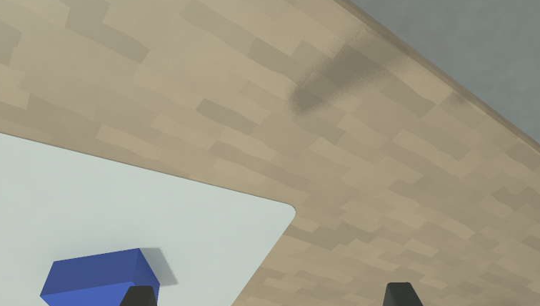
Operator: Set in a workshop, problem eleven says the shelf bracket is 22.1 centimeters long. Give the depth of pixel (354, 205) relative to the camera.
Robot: 25.7 centimeters
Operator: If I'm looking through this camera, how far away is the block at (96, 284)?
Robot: 24.2 centimeters
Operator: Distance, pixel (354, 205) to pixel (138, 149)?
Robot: 14.6 centimeters
